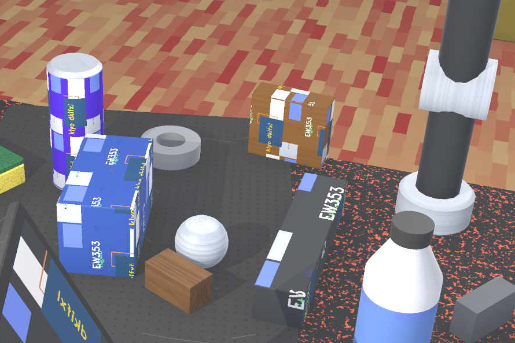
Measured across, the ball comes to 4.7 centimeters.
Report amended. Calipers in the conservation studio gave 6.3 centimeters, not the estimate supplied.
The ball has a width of 6.3 centimeters.
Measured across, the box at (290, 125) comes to 11.6 centimeters.
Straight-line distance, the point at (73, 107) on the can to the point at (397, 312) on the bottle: 51.1 centimeters.
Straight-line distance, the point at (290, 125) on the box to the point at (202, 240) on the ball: 30.5 centimeters.
